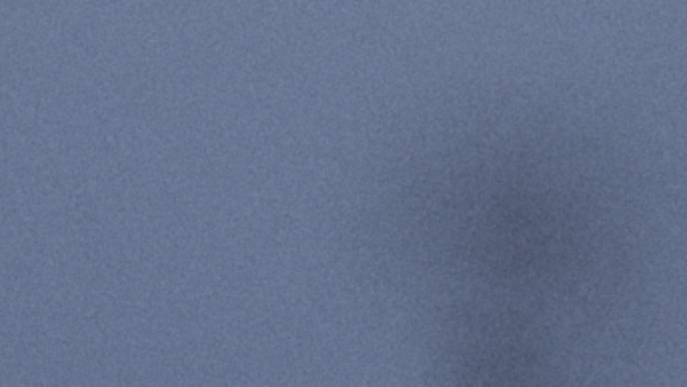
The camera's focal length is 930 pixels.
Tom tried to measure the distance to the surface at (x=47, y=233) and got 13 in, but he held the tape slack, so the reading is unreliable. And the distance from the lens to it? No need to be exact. Around 10 in
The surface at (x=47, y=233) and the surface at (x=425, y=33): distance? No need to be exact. Around 4 in
